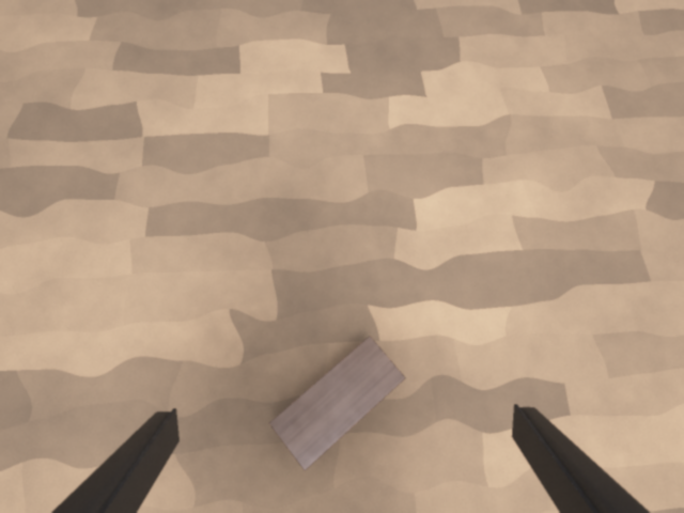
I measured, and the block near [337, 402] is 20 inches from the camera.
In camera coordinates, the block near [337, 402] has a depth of 20 inches.
